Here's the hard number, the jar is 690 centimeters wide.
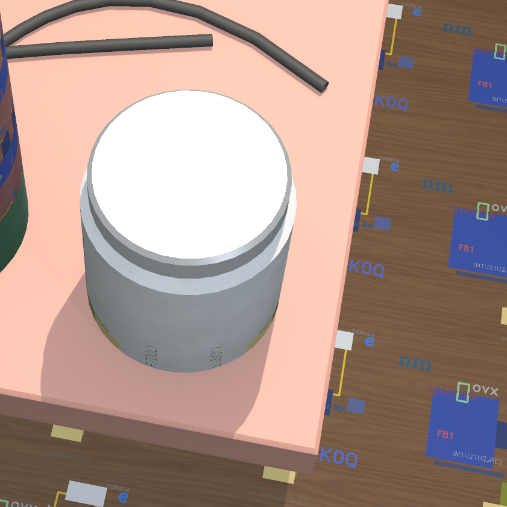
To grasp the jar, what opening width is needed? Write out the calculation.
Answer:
690 centimeters can't be right, so I'll go by the picture.
Depth ≈ 56.4 cm
Edge pixels: (80, 211), (288, 249)
Size in pixels = √((288 − 80)² + (249 − 211)²) = 211 px
Focal length ≈ 1420 px
Actual size = depth × size in pixels ÷ focal length = 56.4 × 211 ÷ 1420 = 8.4 cm
